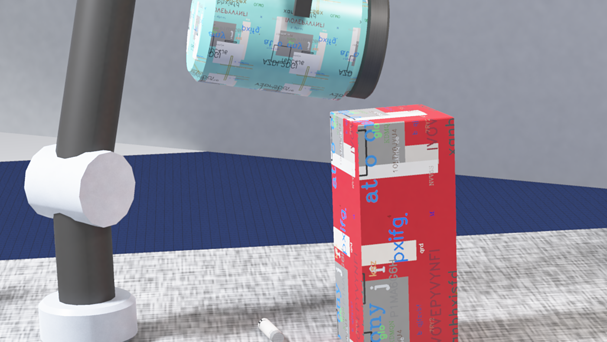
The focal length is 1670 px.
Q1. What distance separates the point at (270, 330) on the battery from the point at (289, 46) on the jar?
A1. 36 cm

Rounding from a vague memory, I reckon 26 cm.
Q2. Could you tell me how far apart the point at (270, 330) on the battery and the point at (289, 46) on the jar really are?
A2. 36 cm

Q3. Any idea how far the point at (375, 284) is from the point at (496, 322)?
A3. 15 cm

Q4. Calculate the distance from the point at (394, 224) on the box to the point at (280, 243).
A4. 331.1 cm

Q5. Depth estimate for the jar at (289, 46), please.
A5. 106.1 cm

